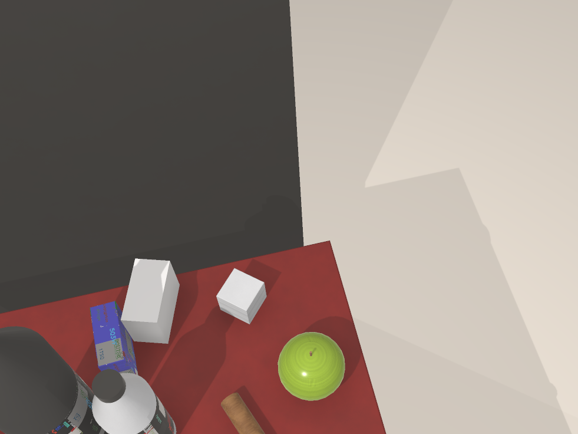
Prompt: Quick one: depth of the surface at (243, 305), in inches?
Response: The depth is 35.7 inches.

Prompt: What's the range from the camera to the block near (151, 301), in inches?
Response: 35 inches or so.

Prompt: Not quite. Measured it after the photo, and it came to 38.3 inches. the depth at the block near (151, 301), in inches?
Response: The depth is 38.3 inches.

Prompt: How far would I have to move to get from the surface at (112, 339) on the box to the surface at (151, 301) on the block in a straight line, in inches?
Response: I get 2.8 inches.

